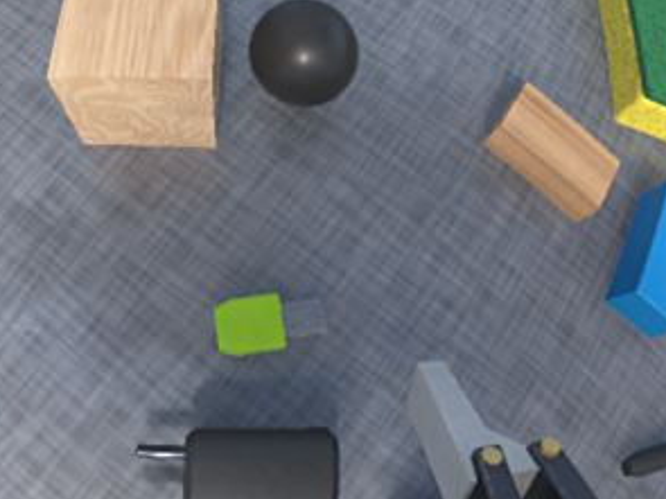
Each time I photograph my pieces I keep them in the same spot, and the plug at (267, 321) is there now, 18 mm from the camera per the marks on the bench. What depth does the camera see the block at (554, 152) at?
20.9 centimetres
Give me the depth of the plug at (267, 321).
I think there's been a mix-up: it looks like 18 centimetres, not 18 mm.
